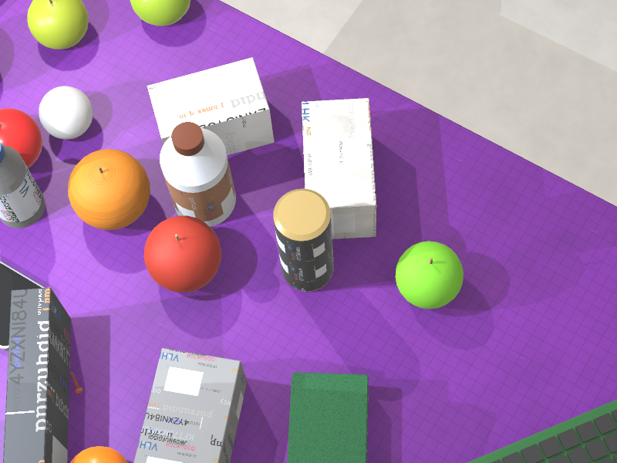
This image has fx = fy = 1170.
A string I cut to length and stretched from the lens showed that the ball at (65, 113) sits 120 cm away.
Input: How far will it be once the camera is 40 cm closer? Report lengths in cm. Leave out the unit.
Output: 80
